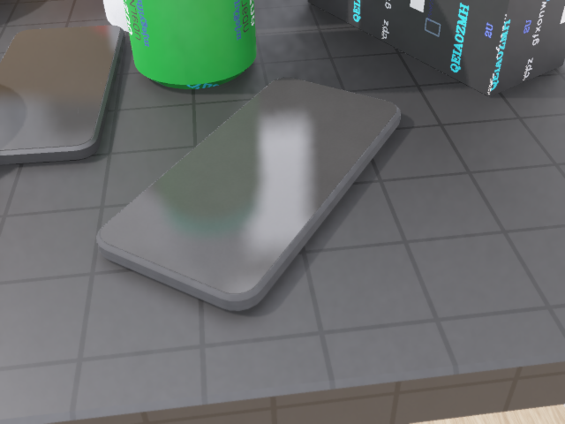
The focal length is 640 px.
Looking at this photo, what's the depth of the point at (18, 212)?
0.277 m
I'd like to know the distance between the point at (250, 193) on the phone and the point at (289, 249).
0.038 m
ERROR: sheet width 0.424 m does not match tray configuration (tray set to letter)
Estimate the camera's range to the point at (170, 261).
0.24 m
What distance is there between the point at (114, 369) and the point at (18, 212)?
0.101 m
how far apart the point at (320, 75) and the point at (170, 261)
0.172 m
